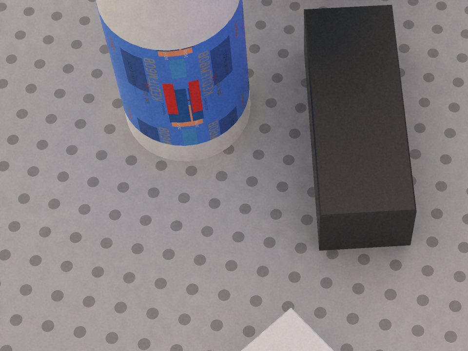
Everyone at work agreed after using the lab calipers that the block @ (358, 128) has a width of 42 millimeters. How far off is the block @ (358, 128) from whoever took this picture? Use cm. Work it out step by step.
Actual size ≈ 4.2 cm, as given
Opposite edges: (310, 130), (405, 123)
Size in the image = √((405 - 310)² + (130 - 123)²) = 95 px
Focal length ≈ 1210 px
Depth = focal length × actual size / size in the image = 1210 × 4.2 / 95 = 53.5 cm
